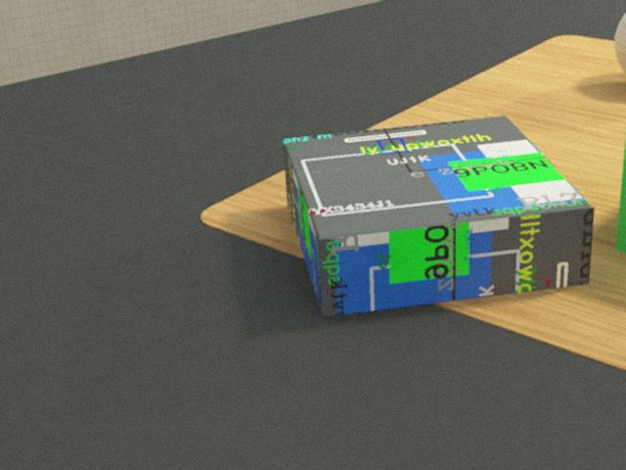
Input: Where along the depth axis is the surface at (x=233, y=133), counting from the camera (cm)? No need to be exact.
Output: 70 cm from the camera.
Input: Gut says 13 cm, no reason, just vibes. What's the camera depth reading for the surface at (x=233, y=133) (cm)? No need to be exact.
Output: 70 cm, roughly.
